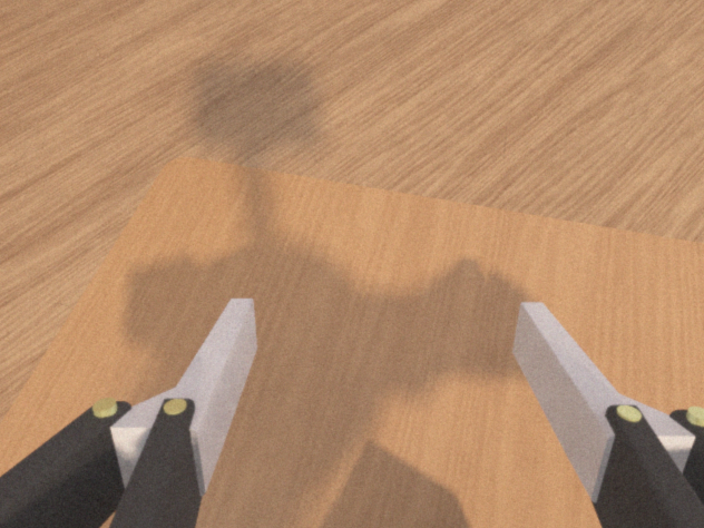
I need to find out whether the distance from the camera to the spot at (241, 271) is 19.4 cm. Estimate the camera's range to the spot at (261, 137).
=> Around 25.9 cm
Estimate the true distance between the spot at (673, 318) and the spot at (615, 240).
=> Around 3.8 cm
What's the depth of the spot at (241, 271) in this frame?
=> Around 21.7 cm
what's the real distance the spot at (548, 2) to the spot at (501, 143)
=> Around 12 cm
